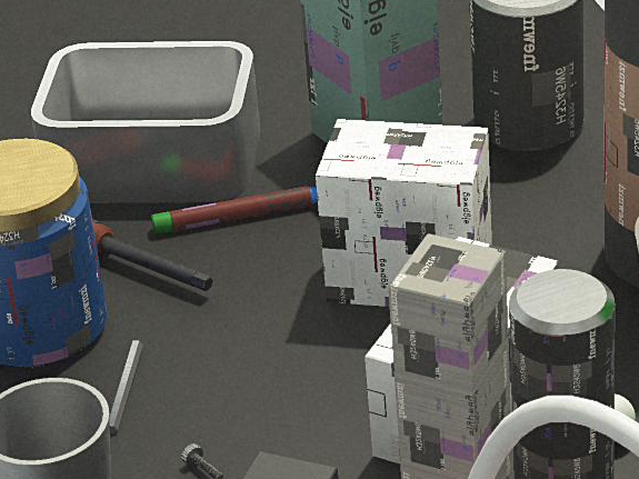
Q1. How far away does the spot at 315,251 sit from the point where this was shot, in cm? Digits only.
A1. 135.4

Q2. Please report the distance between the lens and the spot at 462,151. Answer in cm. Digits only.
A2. 126.3

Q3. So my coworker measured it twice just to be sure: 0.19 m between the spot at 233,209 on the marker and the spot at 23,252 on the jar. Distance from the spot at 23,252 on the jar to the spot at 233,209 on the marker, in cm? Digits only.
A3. 19

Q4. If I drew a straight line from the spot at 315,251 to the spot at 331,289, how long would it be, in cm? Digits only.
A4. 5.6

